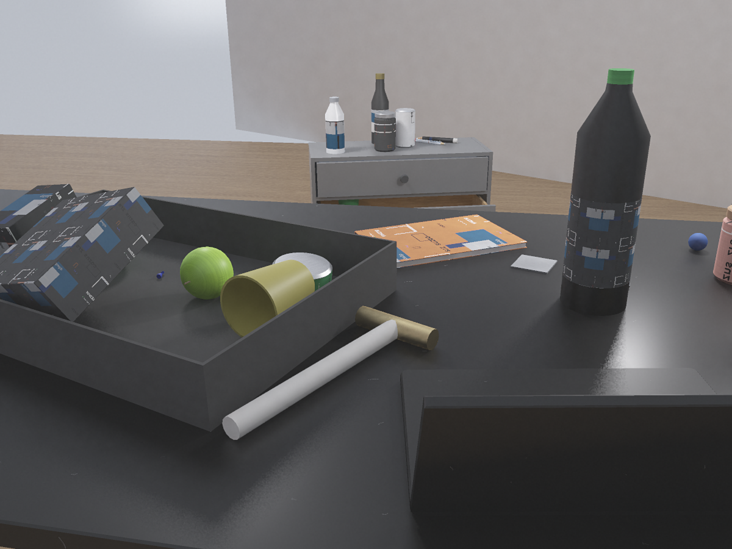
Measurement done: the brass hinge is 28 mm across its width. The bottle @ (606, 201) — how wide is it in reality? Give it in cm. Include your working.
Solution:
Depth ≈ 87.8 cm
Opposite edges: (572, 186), (642, 196)
Apparent size = √((642 − 572)² + (196 − 186)²) = 71 px
Focal length ≈ 690 px
True size = depth × apparent size / focal length = 87.8 × 71 / 690 = 9.0 cm
